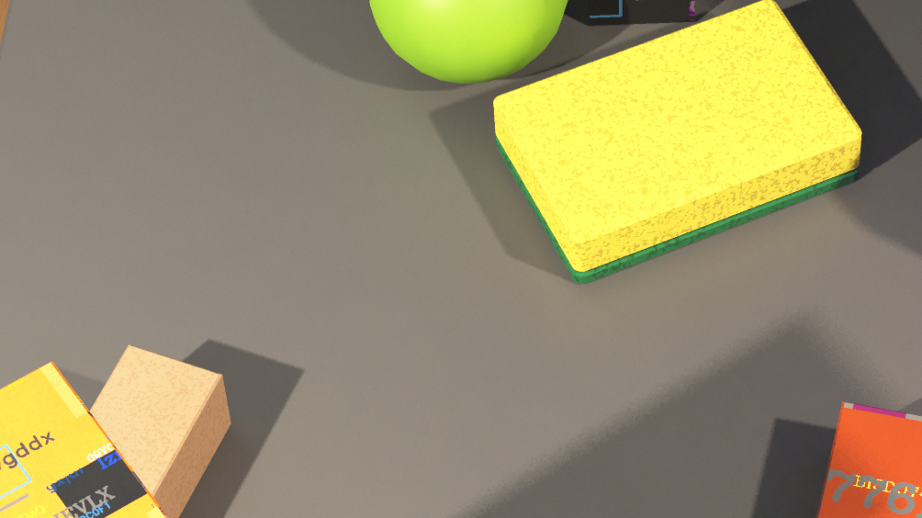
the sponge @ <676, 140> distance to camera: 117 cm
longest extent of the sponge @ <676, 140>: 11 cm
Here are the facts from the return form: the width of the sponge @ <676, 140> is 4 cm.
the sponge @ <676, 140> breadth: 4 cm
